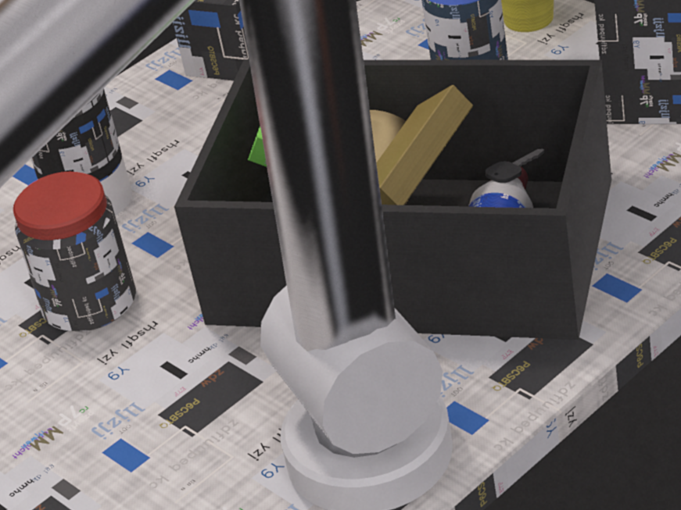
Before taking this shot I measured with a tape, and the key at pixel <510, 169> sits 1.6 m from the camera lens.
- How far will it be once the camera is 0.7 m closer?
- It works out to 0.9 m.
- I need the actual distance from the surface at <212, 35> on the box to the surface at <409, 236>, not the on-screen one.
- I get 0.45 m.
